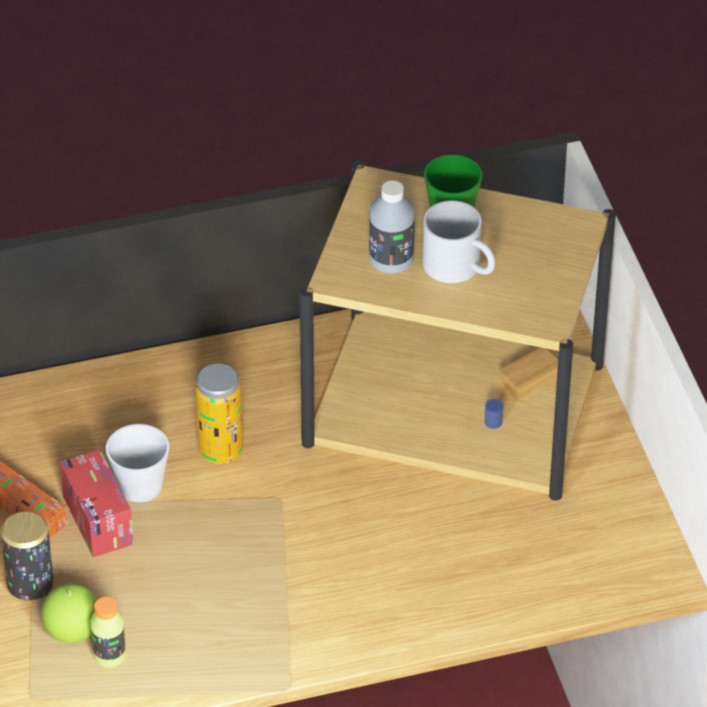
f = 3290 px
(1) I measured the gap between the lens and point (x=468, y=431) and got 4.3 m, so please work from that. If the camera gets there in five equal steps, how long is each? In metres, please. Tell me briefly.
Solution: That comes to 0.86 m.
